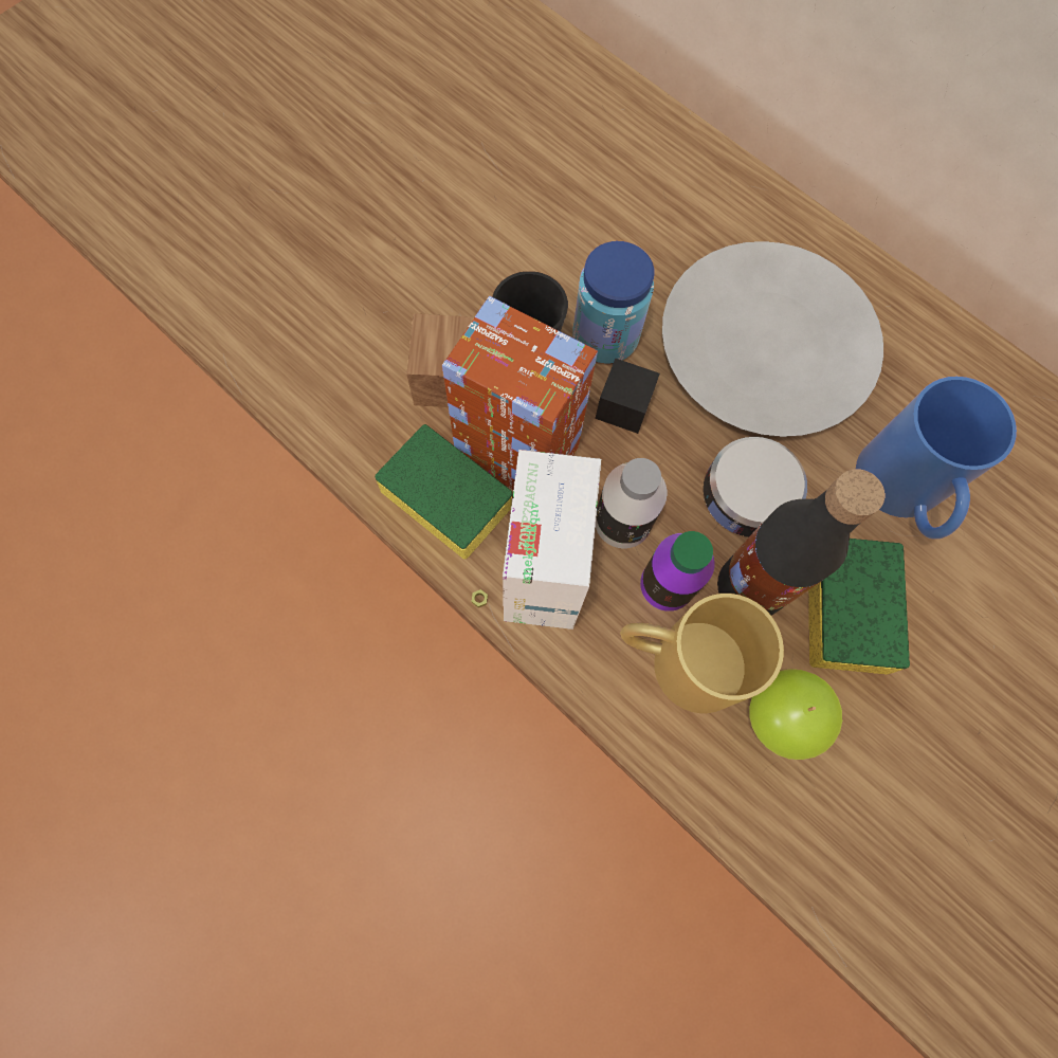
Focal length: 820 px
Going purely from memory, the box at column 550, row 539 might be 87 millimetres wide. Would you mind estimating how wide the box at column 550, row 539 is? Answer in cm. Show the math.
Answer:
Depth ~ 56.6 cm
Endpoints: (508, 535), (592, 544)
Apparent span = sqrt((592 - 508)**2 + (544 - 535)**2) = 84 px
Actual span = depth * apparent span / focal length = 56.6 * 84 / 820 = 5.8 cm
